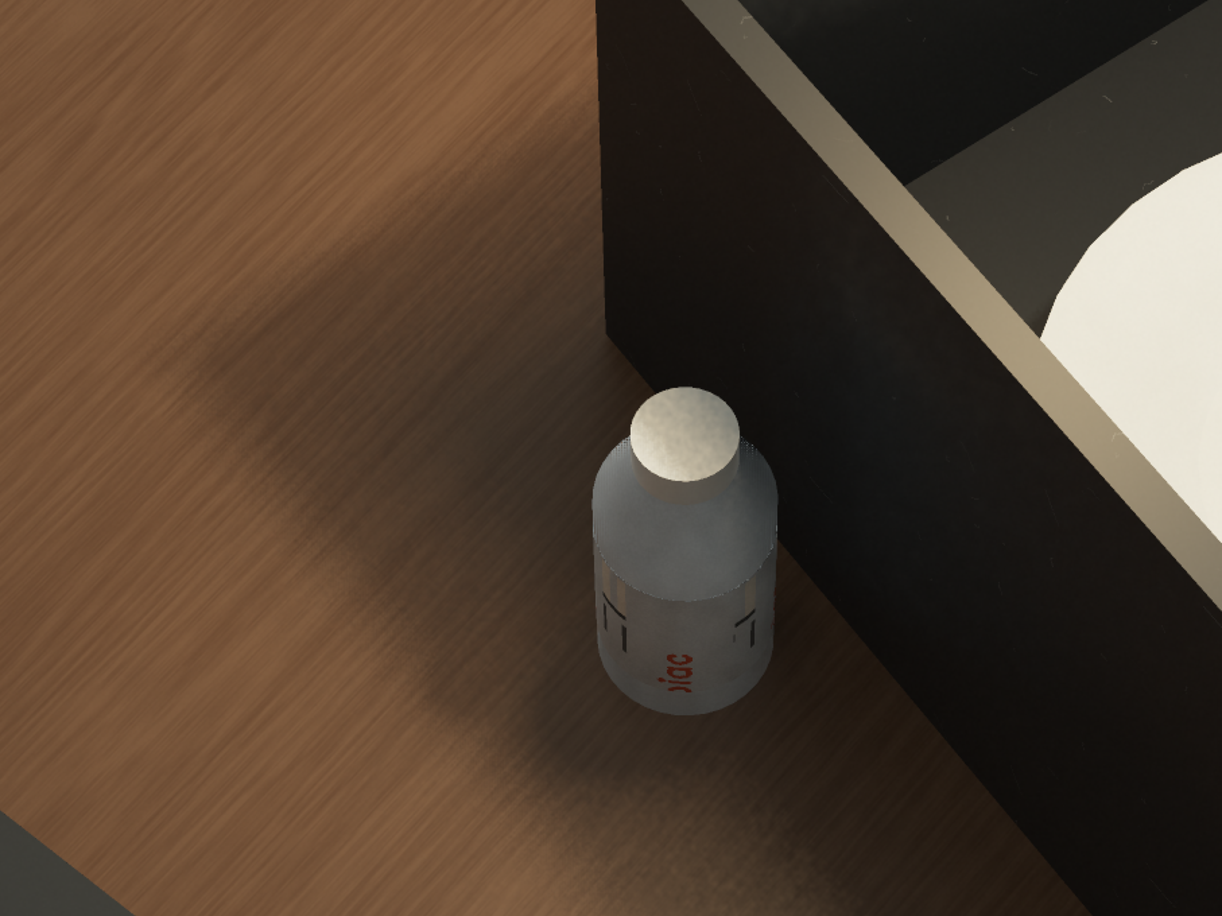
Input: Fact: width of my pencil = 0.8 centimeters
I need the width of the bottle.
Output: 5 centimeters.
